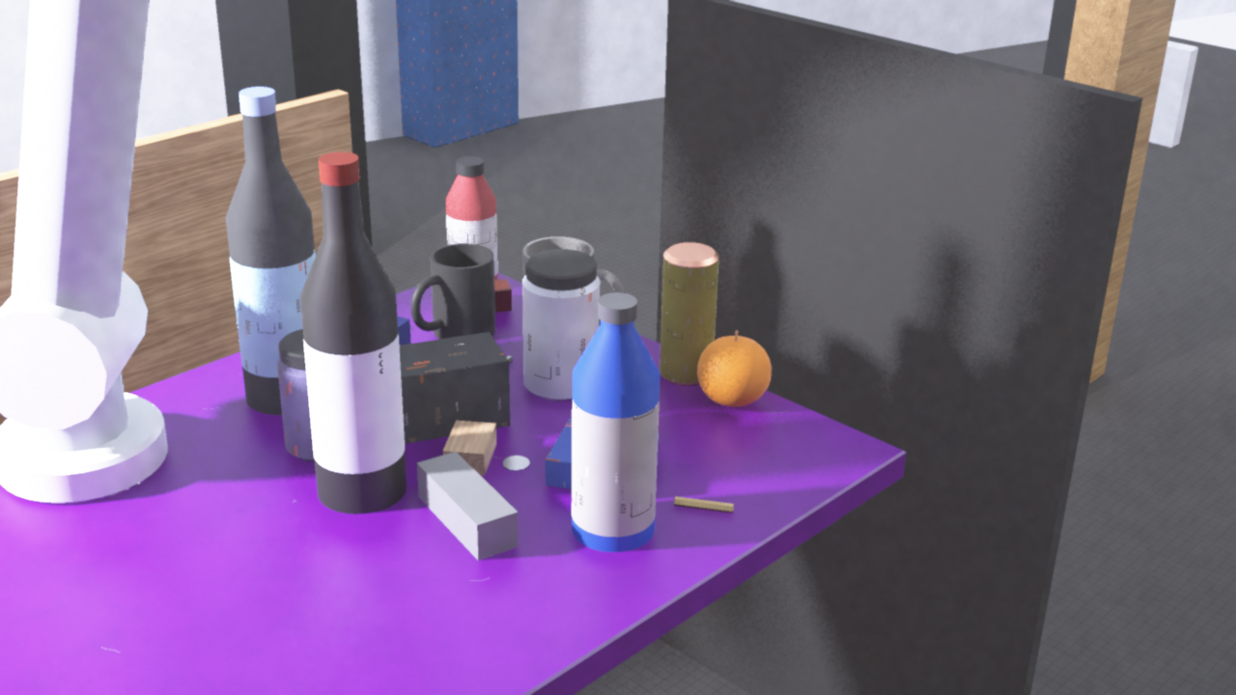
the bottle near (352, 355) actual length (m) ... 0.306
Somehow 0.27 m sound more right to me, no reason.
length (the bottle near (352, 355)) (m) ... 0.306
